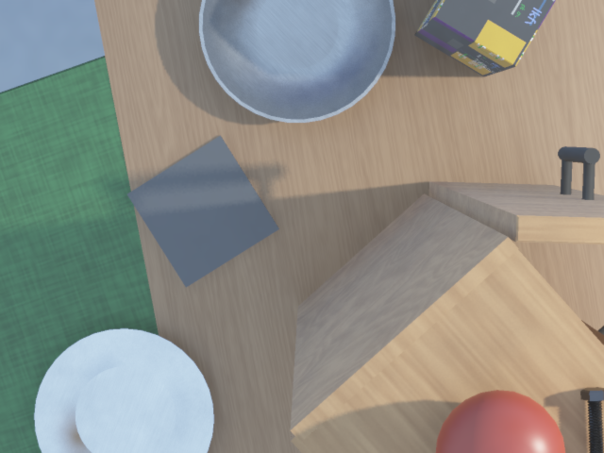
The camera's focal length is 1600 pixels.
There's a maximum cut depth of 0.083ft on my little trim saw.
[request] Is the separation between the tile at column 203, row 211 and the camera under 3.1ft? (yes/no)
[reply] No.
